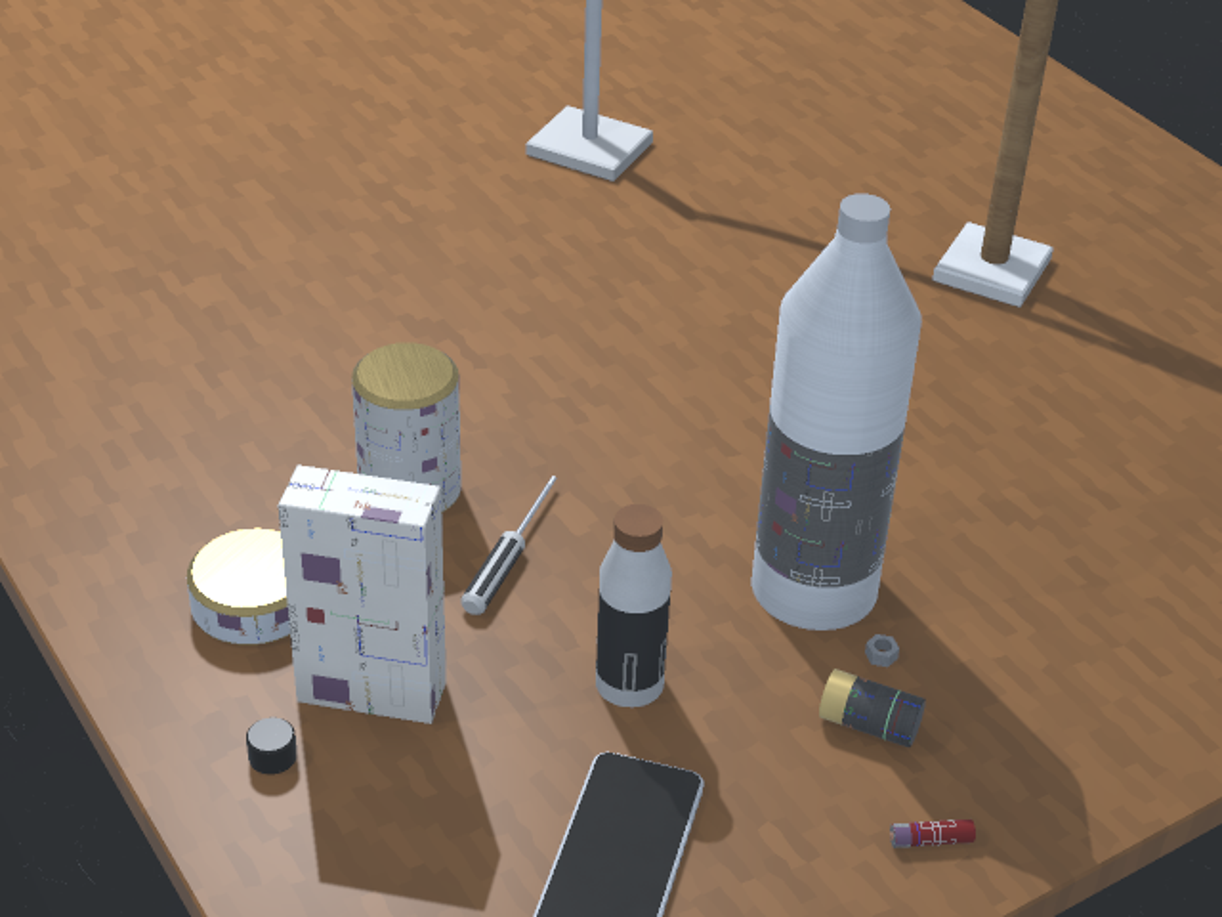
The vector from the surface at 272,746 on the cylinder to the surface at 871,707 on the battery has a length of 38cm.
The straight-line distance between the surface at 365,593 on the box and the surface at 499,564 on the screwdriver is 17cm.
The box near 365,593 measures 10cm across.
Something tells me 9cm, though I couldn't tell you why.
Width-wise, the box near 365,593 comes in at 10cm.
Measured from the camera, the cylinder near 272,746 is 125cm away.
